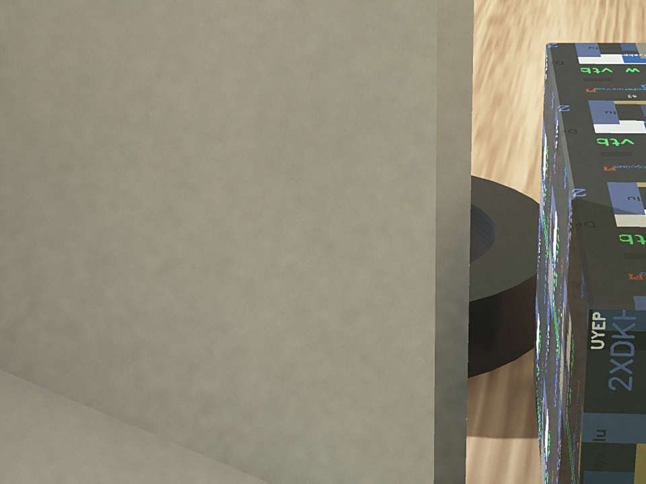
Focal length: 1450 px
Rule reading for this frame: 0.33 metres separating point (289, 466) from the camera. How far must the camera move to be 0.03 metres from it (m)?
0.3 metres
